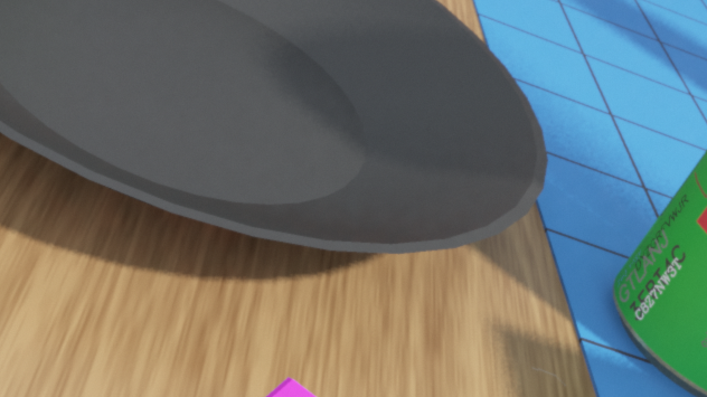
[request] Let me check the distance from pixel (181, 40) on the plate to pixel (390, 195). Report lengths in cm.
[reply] 7.6 cm
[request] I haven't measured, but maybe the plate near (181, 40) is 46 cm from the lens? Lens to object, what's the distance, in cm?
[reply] 32.4 cm
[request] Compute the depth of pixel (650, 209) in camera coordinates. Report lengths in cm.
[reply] 37 cm
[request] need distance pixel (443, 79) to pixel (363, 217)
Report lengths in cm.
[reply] 7.9 cm
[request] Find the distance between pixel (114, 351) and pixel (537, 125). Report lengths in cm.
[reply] 14.5 cm
